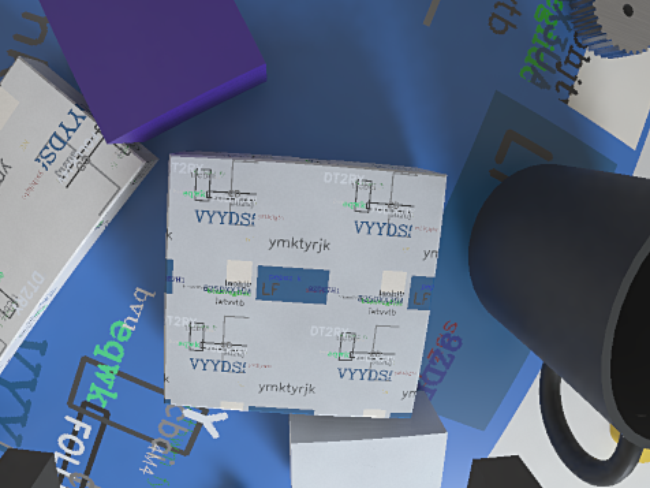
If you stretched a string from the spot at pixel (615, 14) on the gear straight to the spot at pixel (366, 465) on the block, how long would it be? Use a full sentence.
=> Measured in 3D, the distance from the spot at pixel (615, 14) on the gear to the spot at pixel (366, 465) on the block is 21.6 cm.
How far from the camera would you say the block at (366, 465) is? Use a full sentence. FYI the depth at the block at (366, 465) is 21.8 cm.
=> Along the camera's viewing axis, the block at (366, 465) is 21.8 cm out.
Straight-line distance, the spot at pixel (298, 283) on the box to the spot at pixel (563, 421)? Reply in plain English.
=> Straight-line distance, the spot at pixel (298, 283) on the box to the spot at pixel (563, 421): 13.3 cm.
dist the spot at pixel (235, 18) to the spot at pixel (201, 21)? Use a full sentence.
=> From the spot at pixel (235, 18) to the spot at pixel (201, 21) it is 1.1 cm.
